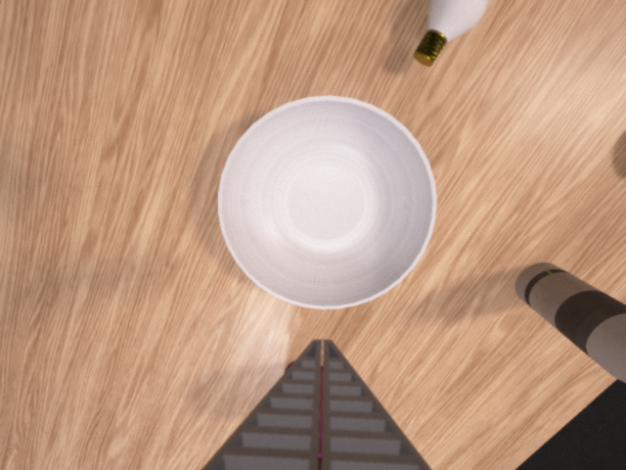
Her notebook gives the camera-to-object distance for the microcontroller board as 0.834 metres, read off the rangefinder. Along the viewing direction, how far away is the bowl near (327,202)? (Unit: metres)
Around 0.266 metres.

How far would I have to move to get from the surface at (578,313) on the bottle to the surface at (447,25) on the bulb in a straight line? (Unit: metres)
roughly 0.23 metres

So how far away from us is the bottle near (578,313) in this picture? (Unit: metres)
Depth: 0.219 metres.

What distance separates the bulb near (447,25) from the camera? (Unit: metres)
The camera is 0.196 metres from the bulb near (447,25).

